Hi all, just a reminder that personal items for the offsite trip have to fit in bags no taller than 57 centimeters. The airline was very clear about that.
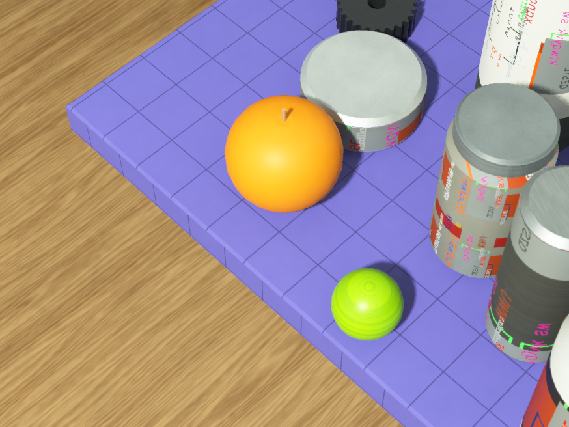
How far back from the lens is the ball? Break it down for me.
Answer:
Physical size: about 4.2 cm
Endpoints: (331, 304), (403, 304)
Size in the image = 403 - 331 = 72 px
Focal length: about 1140 px
Depth = focal length * physical size / size in the image = 1140 * 4.2 / 72 = 66.5 cm
